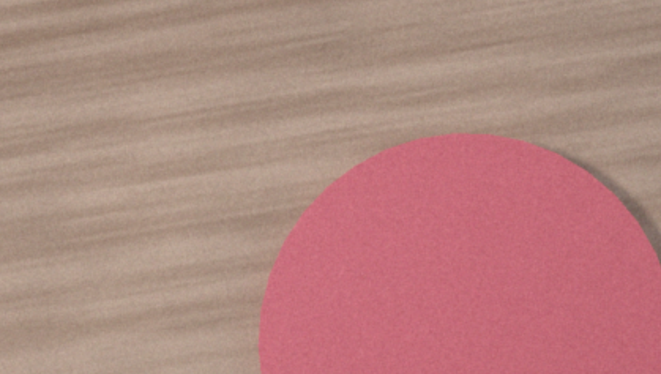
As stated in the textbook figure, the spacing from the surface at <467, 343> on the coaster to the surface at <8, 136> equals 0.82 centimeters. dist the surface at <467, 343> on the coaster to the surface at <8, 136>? 0.82 centimeters can't be right. It looks like about 12.4 centimeters.
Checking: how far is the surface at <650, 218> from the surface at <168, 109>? 11.9 centimeters.
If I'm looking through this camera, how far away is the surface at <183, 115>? 21.2 centimeters.
